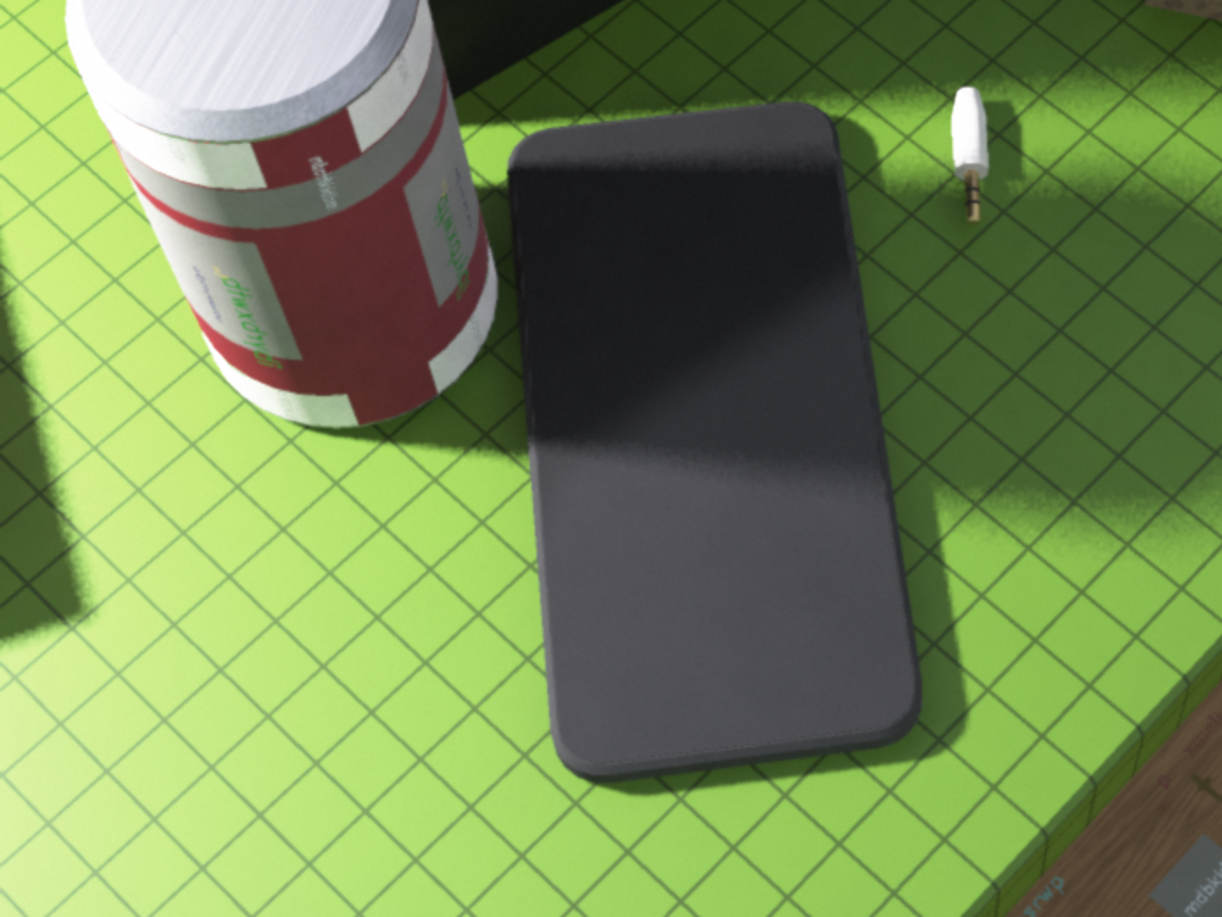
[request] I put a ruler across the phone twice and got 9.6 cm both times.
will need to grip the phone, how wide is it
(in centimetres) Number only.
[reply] 9.6
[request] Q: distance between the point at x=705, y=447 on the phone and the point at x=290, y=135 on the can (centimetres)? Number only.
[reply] 16
